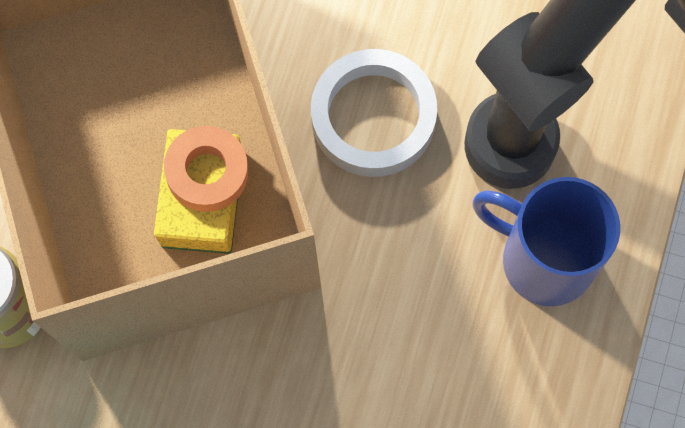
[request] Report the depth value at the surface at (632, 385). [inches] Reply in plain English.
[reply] Maybe 76.1 inches.
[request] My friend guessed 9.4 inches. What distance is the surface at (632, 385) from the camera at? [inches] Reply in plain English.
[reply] The depth is 76.1 inches.
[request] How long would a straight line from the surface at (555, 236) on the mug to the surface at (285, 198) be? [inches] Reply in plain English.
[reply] I get 8.8 inches.
